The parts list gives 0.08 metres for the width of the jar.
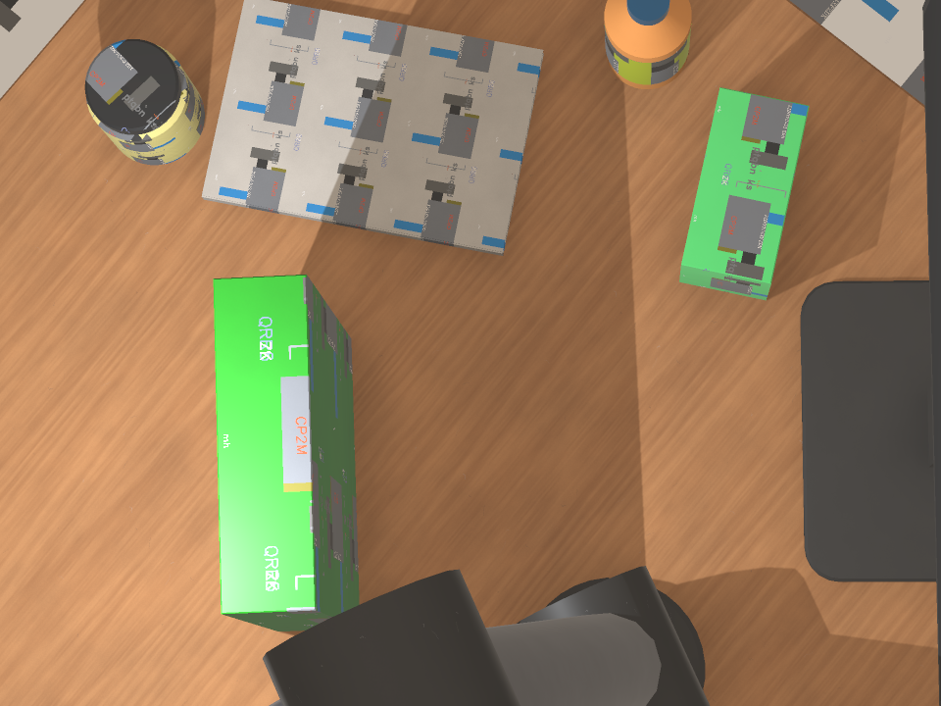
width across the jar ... 0.08 metres.
